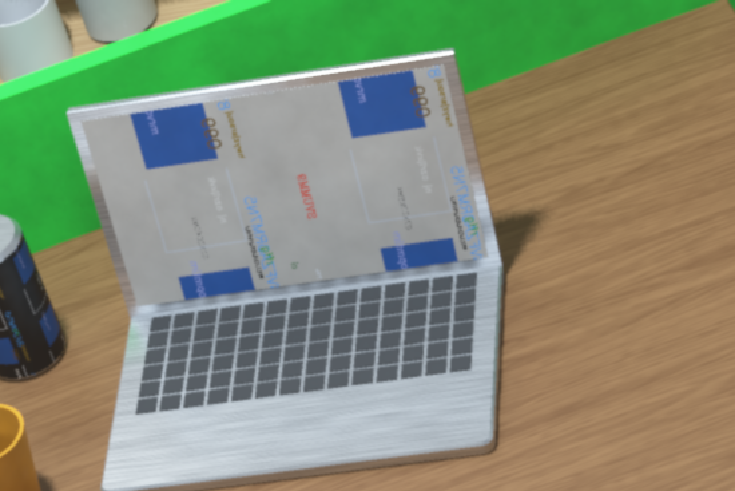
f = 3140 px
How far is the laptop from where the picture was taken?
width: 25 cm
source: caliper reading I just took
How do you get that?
True size = 25.0 cm (from the question)
Endpoints: (123, 295), (499, 246)
Size in the image = sqrt((499 - 123)**2 + (295 - 246)**2) = 379 px
Depth = focal length * true size / size in the image = 3140 * 25.0 / 379 = 207.1 cm
